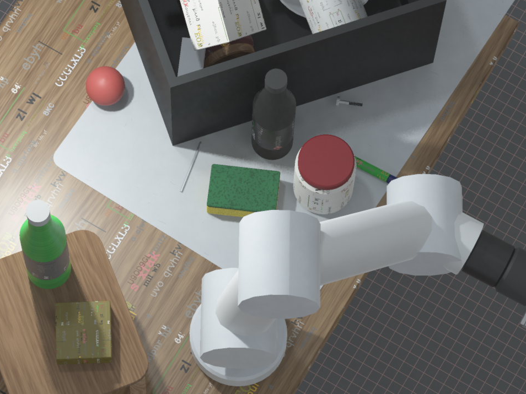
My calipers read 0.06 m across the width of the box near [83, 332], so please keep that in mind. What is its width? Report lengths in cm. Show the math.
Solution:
True span = 6.0 cm (your figure)
So the width is 6.0 cm.
